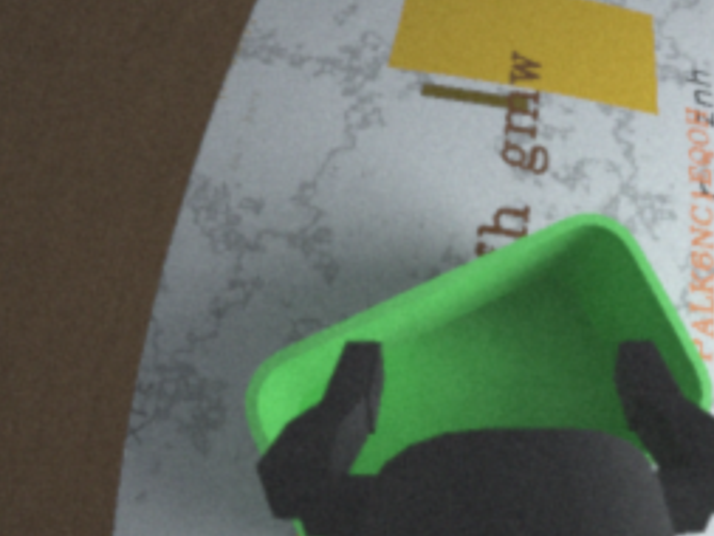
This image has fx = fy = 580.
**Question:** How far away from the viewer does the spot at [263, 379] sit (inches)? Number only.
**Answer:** 8.2

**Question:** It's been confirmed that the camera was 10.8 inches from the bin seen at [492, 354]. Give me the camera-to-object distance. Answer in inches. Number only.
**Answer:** 10.8

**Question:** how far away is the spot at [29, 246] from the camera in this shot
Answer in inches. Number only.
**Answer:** 50.4

